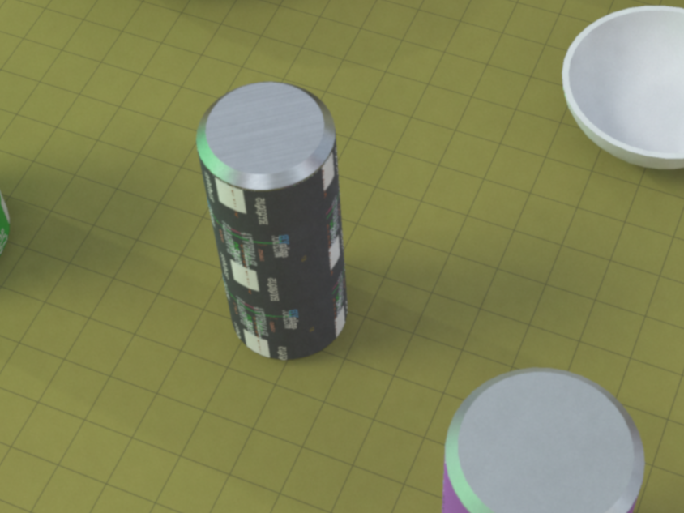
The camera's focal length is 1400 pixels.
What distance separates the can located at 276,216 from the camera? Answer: The camera sees the can located at 276,216 at a depth of 531 mm.
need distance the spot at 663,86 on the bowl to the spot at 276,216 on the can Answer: The direct distance between the spot at 663,86 on the bowl and the spot at 276,216 on the can works out to 262 mm.
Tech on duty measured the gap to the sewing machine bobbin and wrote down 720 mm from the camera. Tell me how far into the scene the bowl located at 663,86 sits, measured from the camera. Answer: The distance between the lens and the bowl located at 663,86 is 701 mm.
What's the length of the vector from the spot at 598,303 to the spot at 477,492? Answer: Taking depth into account, the spot at 598,303 and the spot at 477,492 are 204 mm apart.
